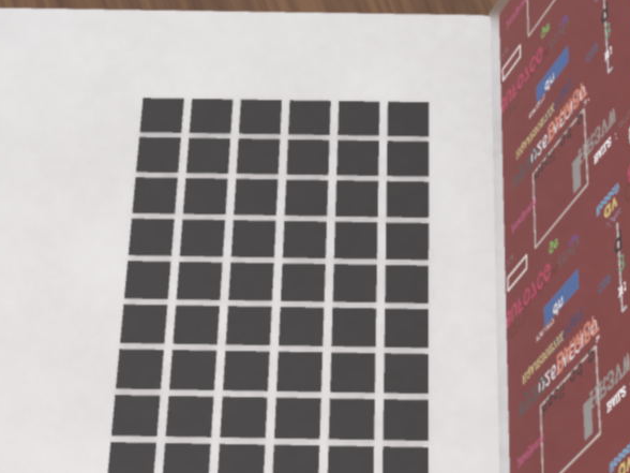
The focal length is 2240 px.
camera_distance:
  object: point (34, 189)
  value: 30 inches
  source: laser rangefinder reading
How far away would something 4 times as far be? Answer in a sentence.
Going by the figure you gave, it's 120 inches.
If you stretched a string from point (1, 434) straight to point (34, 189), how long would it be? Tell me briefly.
3.7 inches
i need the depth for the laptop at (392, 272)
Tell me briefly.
Depth: 29.1 inches.
